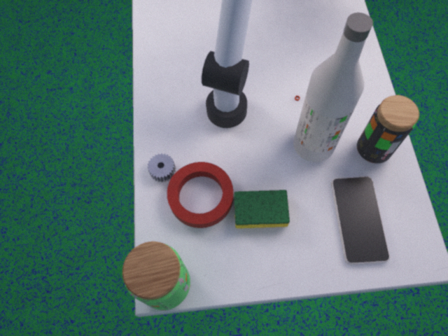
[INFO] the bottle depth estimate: 55.5 centimetres
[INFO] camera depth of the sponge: 67.1 centimetres
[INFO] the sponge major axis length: 8.8 centimetres
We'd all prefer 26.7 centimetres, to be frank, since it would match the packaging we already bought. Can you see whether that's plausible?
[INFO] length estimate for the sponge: 8.8 centimetres
